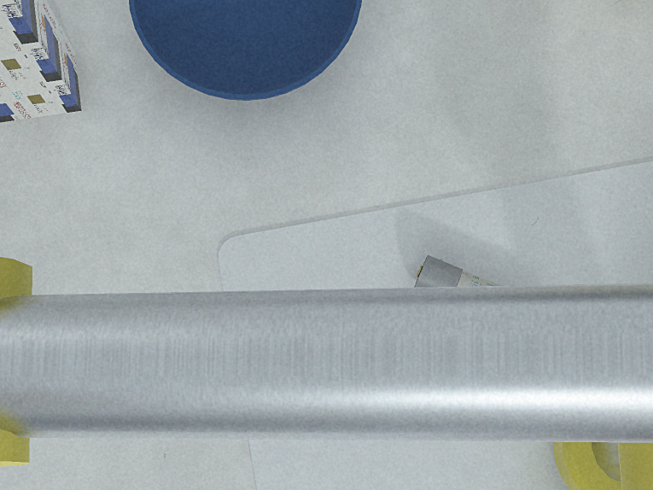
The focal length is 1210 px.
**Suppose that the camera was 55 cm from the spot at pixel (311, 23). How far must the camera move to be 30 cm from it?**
25 cm

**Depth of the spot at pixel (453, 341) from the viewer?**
23 cm

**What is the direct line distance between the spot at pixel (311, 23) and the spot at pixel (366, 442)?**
19 cm

